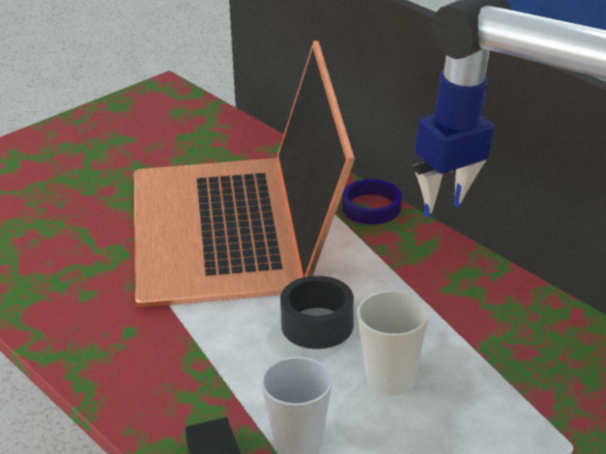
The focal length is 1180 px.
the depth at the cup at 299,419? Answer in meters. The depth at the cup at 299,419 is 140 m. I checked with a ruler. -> Roughly 1.35 m. The 140 m figure must have the wrong number or unit.
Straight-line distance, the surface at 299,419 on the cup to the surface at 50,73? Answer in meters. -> 2.5 m
